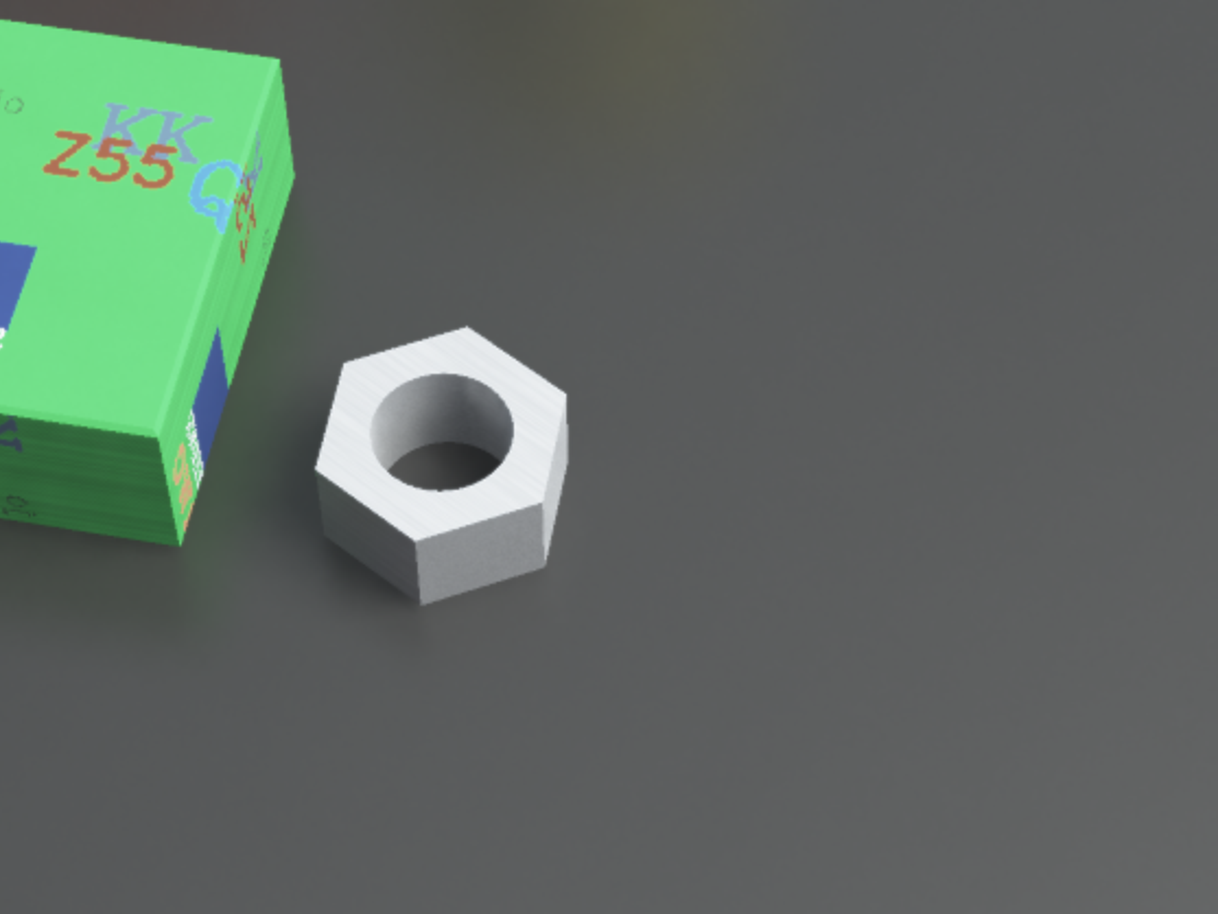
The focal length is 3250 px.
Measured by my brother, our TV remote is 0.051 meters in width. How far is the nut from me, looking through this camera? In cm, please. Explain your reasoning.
Real size ≈ 3.4 cm
Edge pixels: (324, 440), (559, 491)
Size in the image = √((559 - 324)² + (491 - 440)²) = 240 px
Distance = focal length · real size / size in the image = 3250 · 3.4 / 240 = 46.0 cm
